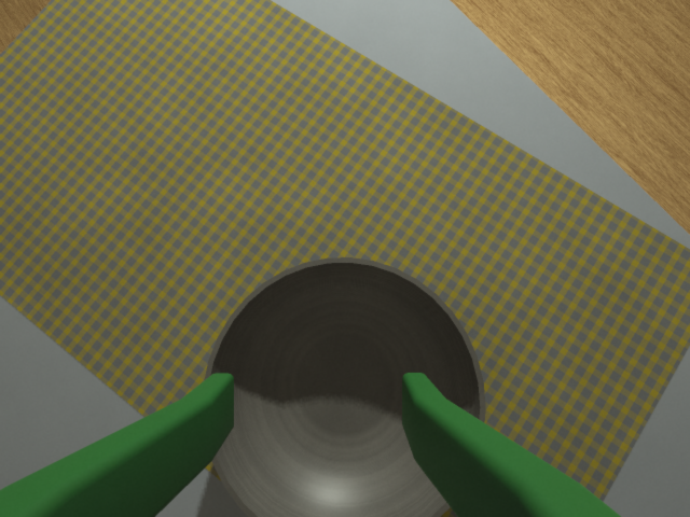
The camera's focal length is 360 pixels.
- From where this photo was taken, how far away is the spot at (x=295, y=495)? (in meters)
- approximately 0.2 m
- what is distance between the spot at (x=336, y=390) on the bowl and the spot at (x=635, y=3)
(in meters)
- approximately 1.48 m
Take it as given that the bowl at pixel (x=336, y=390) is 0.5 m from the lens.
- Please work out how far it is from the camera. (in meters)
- 0.5 m
